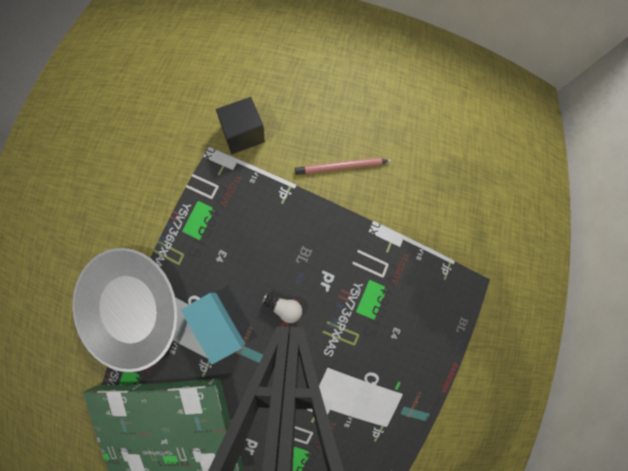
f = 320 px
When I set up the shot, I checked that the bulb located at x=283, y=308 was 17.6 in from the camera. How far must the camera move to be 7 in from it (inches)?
Going by the figure you gave, it's 10.6 in.

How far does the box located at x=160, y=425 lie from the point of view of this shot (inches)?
The depth is 14.9 in.

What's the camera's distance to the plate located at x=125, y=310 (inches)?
17.4 in from the camera.

